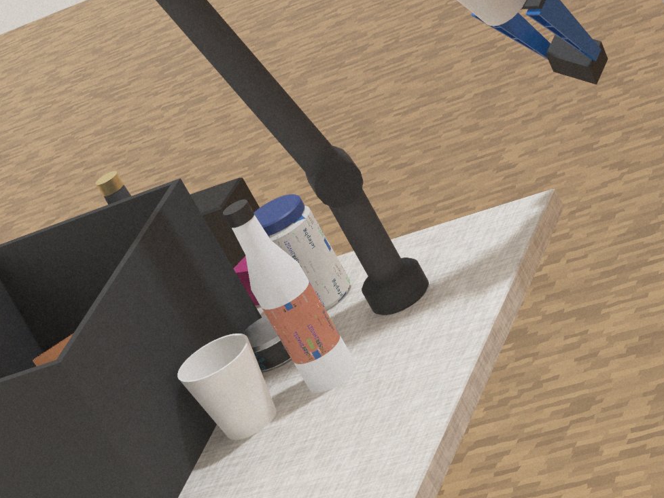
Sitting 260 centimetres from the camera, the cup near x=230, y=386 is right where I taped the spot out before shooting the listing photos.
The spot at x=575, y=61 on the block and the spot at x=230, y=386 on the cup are 53 centimetres apart.
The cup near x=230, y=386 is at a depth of 260 centimetres.
